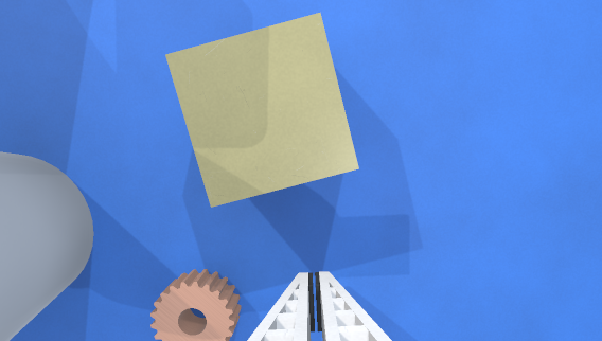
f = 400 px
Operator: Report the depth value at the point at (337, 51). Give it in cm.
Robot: 15.5 cm
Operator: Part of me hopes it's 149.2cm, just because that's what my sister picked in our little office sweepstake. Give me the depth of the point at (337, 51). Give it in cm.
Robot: 15.5 cm
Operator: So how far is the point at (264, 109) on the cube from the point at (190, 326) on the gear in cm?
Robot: 9.7 cm
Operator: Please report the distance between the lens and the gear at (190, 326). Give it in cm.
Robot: 15.7 cm
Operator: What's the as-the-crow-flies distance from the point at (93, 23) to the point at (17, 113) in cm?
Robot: 4.7 cm
